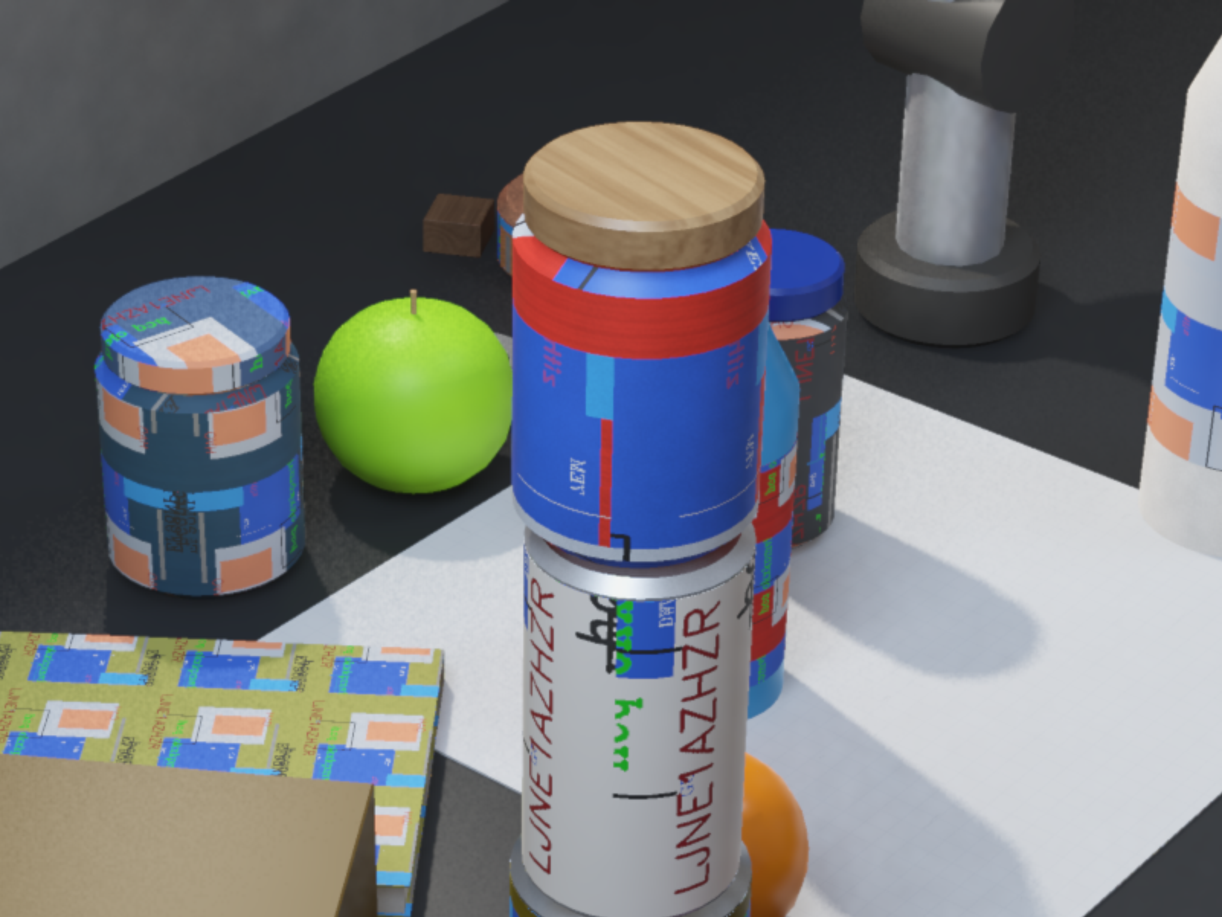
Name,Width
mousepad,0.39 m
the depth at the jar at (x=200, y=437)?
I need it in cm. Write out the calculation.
Physical size: about 7.8 cm
Edges: (101, 444), (300, 431)
Size in the image = sqrt((300 - 101)^2 + (444 - 431)^2) = 199 px
Focal length: about 3340 px
Distance from the camera = focal length * physical size / size in the image = 3340 * 7.8 / 199 = 130.9 cm
